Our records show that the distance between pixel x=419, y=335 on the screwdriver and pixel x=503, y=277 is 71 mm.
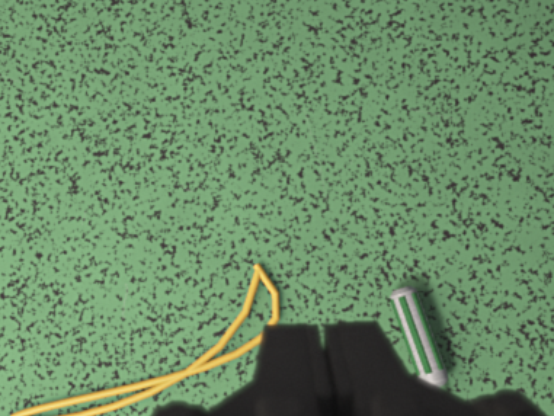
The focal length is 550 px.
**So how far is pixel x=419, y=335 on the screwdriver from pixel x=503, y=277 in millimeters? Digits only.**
71

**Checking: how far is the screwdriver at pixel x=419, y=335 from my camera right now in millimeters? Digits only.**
347

